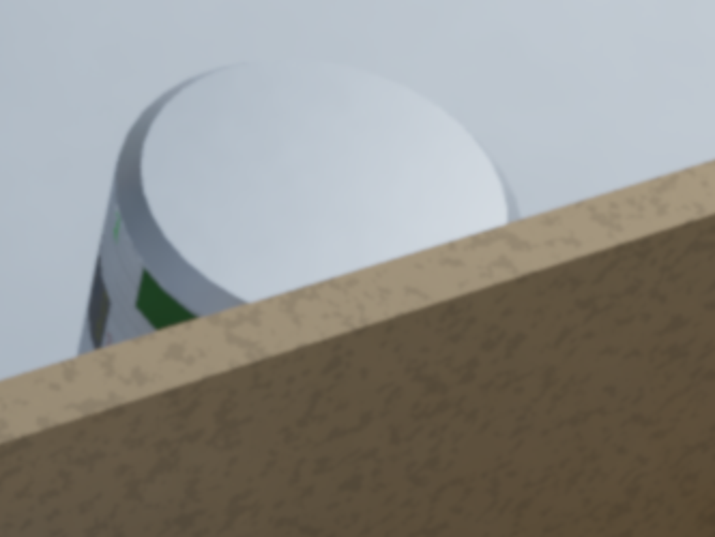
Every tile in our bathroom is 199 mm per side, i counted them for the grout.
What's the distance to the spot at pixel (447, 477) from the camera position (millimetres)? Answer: Approximately 437 mm
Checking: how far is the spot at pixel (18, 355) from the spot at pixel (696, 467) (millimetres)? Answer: Approximately 176 mm
